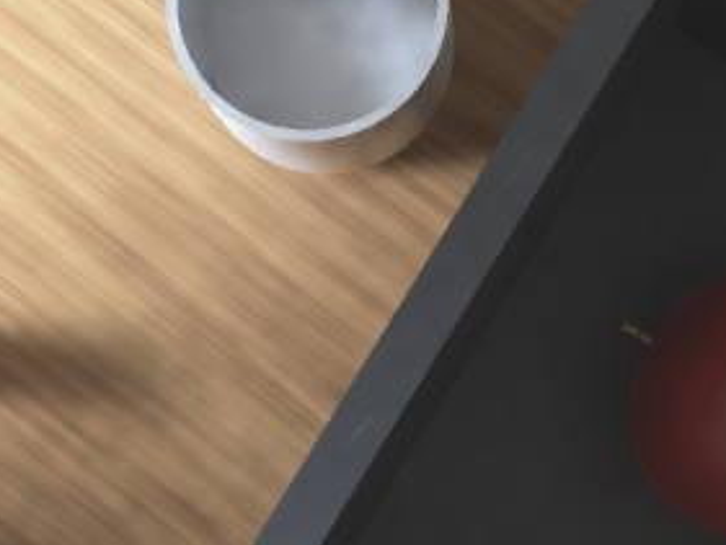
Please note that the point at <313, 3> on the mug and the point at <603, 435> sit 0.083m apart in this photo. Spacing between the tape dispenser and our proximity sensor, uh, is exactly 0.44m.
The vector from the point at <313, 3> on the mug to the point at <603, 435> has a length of 0.083m.
